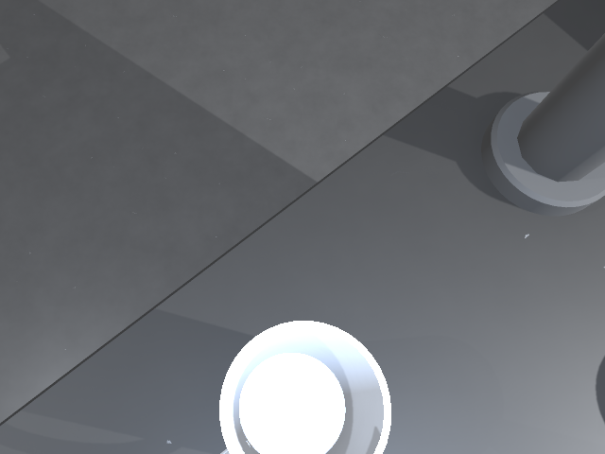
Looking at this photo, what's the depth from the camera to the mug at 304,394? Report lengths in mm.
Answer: Roughly 316 mm.
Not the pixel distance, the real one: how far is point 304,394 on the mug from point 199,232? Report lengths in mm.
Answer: About 847 mm.
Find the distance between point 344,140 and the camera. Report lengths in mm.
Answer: It's about 1225 mm away.
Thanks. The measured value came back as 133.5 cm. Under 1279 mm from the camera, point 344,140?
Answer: no
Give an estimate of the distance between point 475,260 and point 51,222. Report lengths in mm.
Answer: Straight line: 1094 mm.
